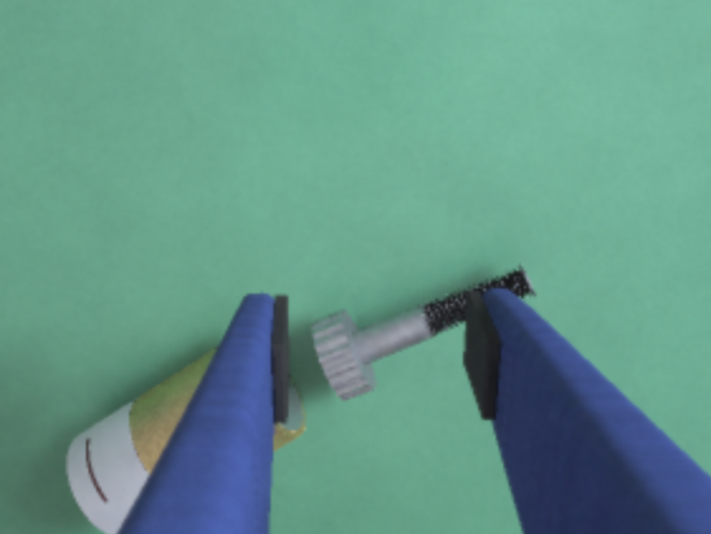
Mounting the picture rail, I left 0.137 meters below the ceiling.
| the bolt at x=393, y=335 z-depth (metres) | 0.221 |
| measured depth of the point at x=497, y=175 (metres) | 0.221 |
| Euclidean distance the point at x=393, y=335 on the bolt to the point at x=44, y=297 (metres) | 0.103 |
